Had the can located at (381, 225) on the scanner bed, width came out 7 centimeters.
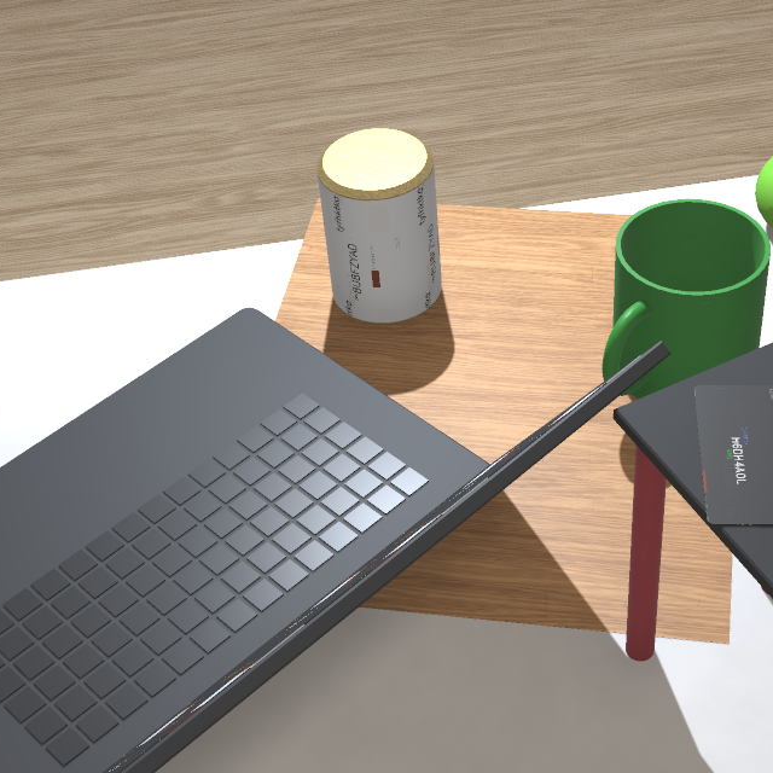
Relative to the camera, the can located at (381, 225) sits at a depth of 98 centimeters.
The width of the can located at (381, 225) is 7 centimeters.
